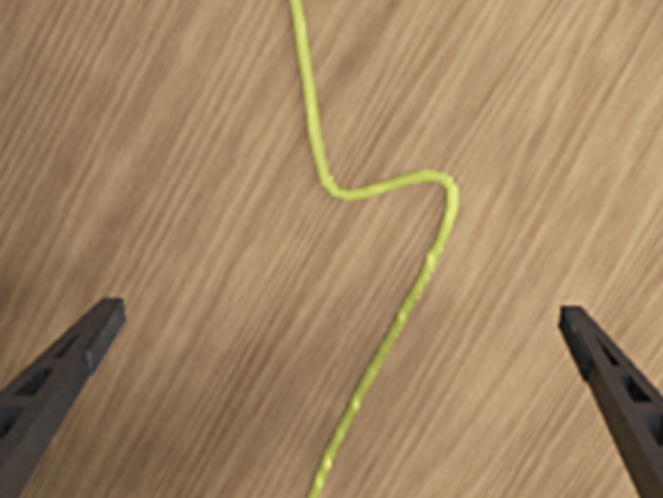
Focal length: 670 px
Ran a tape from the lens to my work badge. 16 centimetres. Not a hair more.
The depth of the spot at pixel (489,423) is 21.3 centimetres.
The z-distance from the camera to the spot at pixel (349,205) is 20.2 centimetres.
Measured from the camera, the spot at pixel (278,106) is 19.7 centimetres away.
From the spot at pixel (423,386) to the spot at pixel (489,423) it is 2.4 centimetres.
